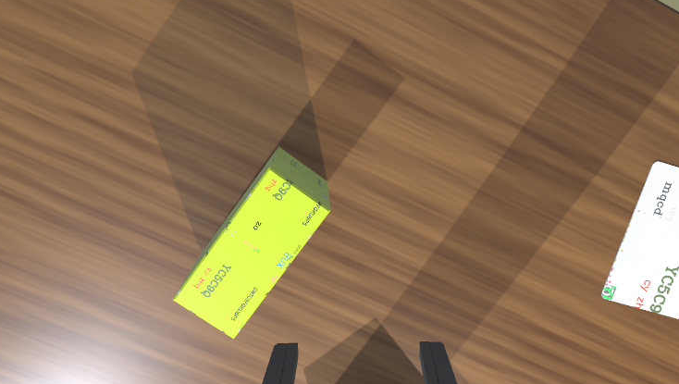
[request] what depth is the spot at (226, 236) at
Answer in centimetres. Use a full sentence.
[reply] The distance from the camera to the spot at (226, 236) is 25.9 cm.
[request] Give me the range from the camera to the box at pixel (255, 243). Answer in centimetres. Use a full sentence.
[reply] Along the camera's viewing axis, the box at pixel (255, 243) is 26 cm out.
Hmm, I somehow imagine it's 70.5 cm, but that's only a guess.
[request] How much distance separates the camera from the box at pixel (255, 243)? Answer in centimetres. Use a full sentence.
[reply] The distance from the camera to the box at pixel (255, 243) is 26 cm.
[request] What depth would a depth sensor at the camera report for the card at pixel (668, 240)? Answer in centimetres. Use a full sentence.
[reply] The camera sees the card at pixel (668, 240) at a depth of 34.1 cm.
